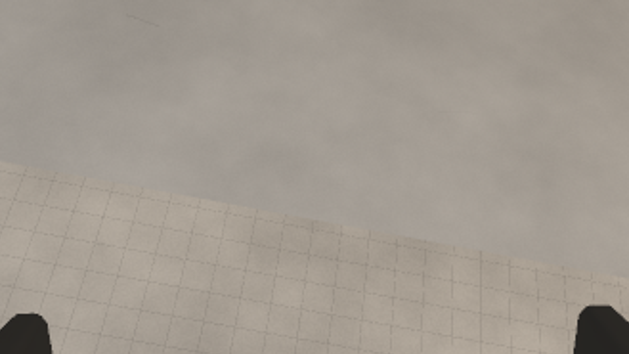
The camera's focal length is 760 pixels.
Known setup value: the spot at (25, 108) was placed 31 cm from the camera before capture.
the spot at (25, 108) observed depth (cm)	31
